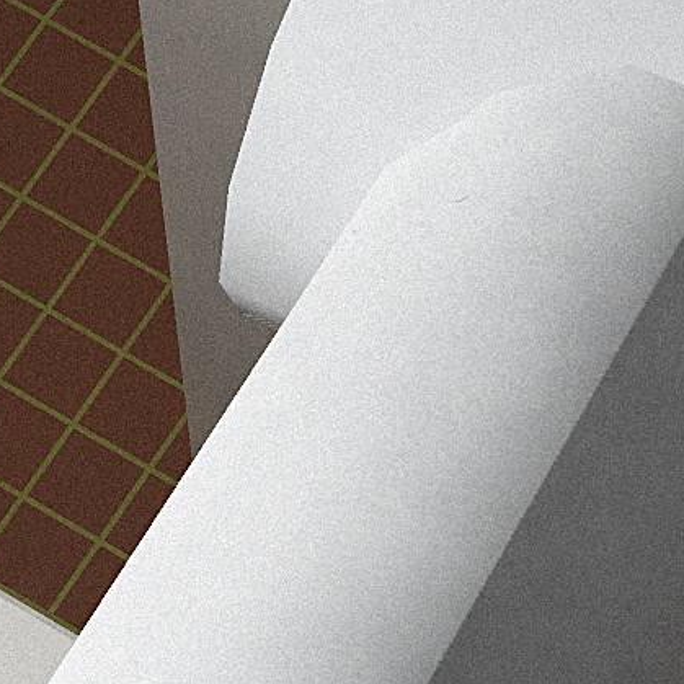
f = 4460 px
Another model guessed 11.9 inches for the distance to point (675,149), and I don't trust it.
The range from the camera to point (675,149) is 21.9 inches.
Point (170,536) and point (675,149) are 3.3 inches apart.
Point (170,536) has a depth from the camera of 20.6 inches.
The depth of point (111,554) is 74.6 inches.
